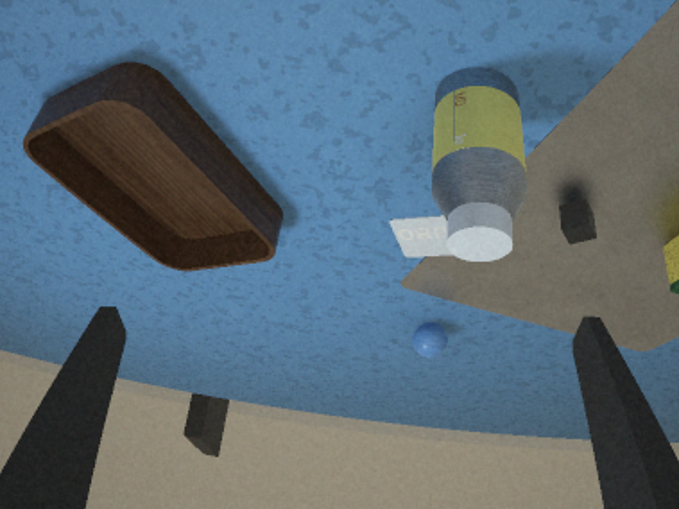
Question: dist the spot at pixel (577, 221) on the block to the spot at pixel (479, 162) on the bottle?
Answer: The segment joining the spot at pixel (577, 221) on the block and the spot at pixel (479, 162) on the bottle has a length of 14.4 cm.

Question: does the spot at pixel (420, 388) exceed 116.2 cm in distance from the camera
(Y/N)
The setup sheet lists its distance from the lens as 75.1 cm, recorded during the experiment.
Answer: N.

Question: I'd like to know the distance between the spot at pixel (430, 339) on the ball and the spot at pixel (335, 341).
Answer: The vector from the spot at pixel (430, 339) on the ball to the spot at pixel (335, 341) has a length of 13.8 cm.

